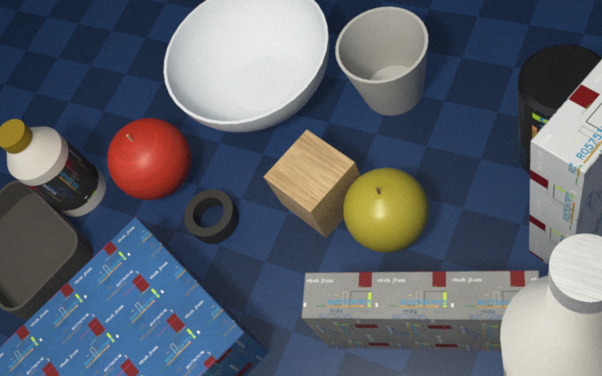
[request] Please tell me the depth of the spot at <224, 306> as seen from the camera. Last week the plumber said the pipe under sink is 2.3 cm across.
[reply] ~64.2 cm
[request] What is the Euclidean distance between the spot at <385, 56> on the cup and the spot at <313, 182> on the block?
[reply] ~17.1 cm
